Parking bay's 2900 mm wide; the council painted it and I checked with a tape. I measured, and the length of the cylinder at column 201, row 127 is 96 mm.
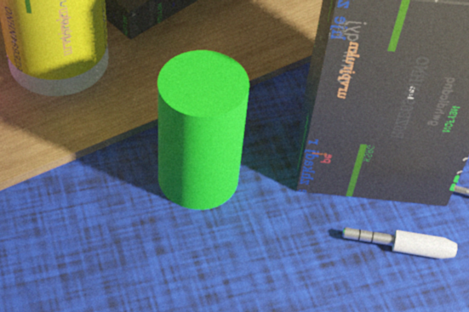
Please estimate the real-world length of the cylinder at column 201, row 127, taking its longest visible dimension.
96 mm
